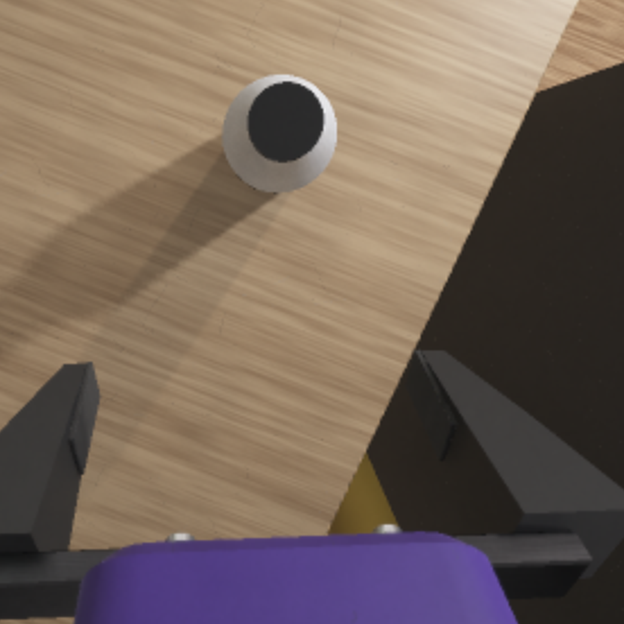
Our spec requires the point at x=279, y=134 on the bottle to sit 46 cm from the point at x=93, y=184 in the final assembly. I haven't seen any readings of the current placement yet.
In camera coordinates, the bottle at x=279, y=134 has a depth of 20 cm.
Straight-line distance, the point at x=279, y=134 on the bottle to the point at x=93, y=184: 20 cm.
